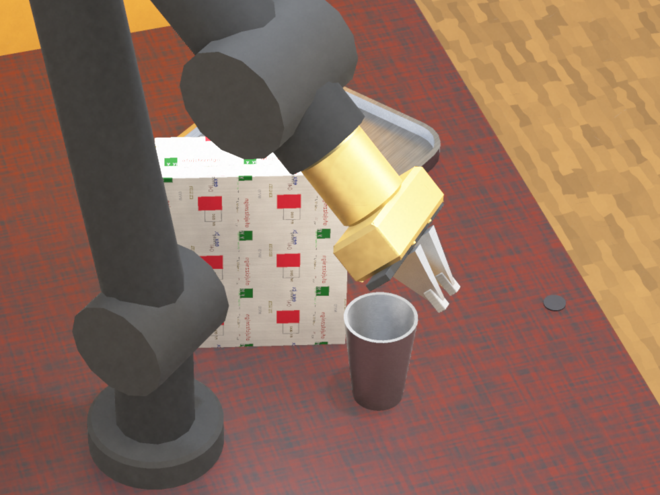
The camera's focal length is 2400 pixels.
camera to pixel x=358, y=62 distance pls approximately 258 cm
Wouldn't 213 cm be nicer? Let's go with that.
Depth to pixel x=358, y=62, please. approximately 258 cm
